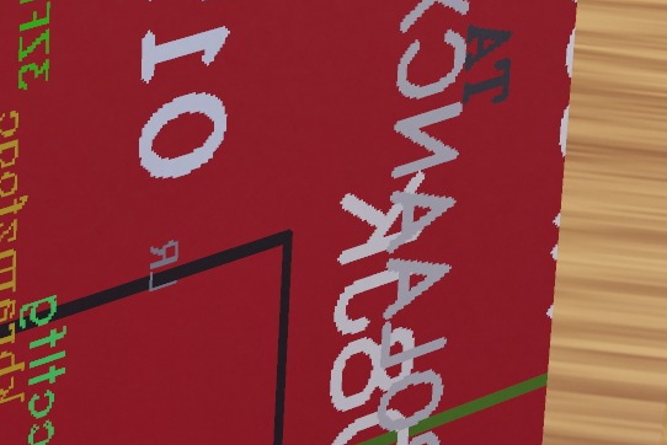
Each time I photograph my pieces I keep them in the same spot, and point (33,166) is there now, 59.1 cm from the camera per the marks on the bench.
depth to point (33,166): 59.1 cm
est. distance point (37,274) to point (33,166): 1.8 cm
